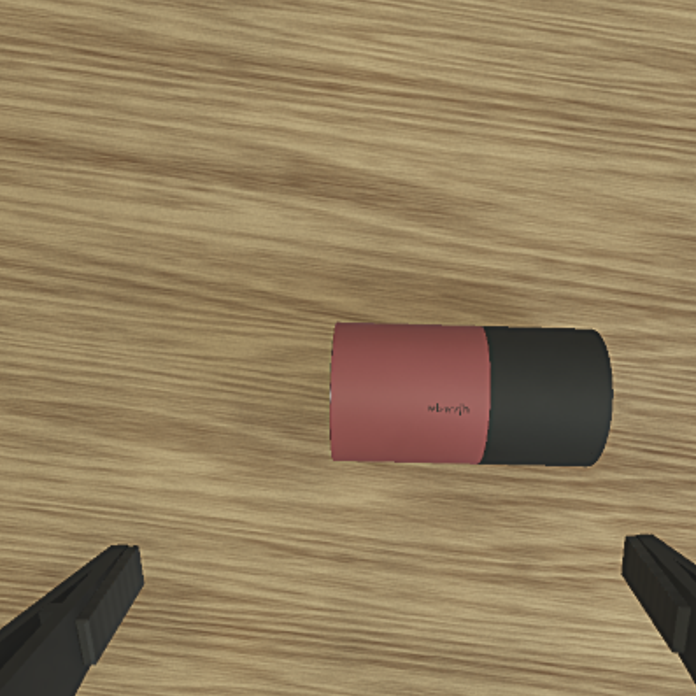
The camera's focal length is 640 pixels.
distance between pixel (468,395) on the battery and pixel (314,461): 5cm
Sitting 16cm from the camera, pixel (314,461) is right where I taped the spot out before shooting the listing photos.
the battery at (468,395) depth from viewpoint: 13cm
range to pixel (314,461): 16cm
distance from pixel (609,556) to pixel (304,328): 10cm
